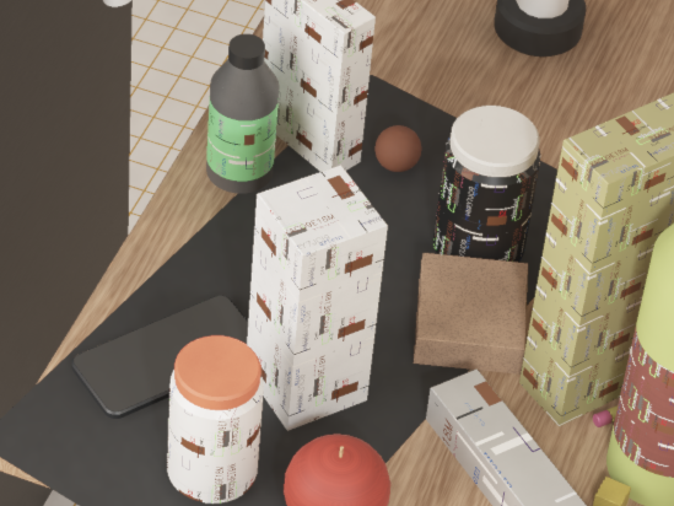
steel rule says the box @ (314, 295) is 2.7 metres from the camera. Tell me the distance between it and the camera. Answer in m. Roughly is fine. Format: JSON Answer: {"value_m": 2.7}
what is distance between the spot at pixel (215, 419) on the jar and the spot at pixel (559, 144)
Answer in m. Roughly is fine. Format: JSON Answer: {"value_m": 0.7}
